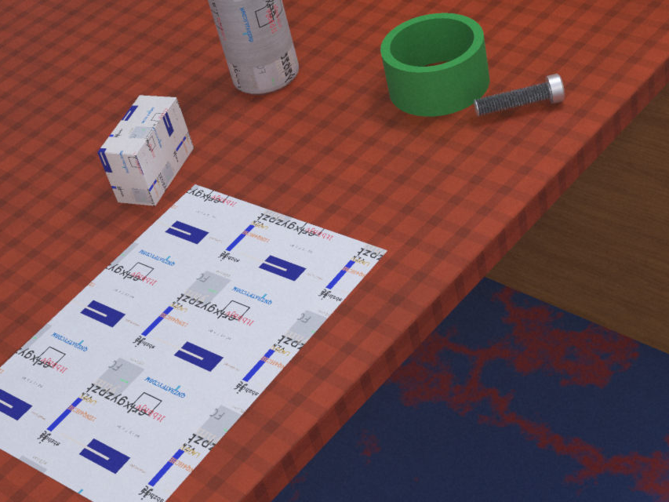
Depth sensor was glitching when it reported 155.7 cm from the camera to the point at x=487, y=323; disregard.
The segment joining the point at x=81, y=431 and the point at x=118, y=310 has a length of 12.4 cm.
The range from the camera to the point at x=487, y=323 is 186.9 cm.
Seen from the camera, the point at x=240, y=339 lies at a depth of 93.5 cm.
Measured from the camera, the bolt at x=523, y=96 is 106.3 cm away.
